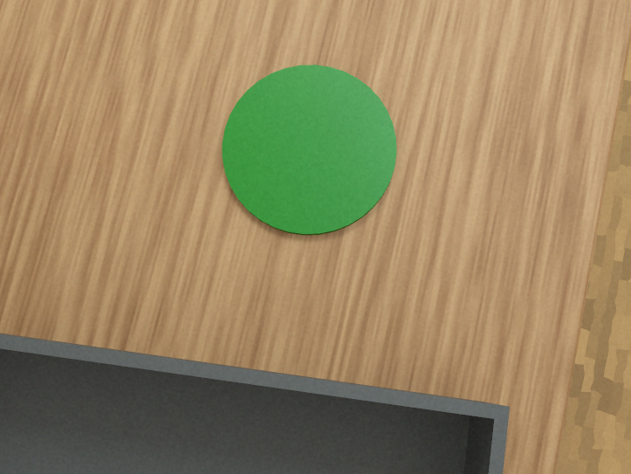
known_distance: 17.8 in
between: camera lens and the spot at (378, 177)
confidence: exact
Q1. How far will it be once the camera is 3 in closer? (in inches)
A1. 14.8 in

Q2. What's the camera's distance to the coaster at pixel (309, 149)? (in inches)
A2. 18 in

